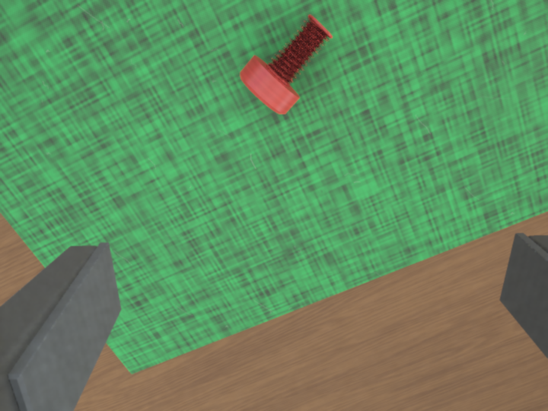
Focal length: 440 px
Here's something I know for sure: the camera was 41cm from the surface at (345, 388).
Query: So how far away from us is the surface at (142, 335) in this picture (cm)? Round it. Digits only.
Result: 38
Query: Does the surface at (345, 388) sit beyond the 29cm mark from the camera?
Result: Yes.
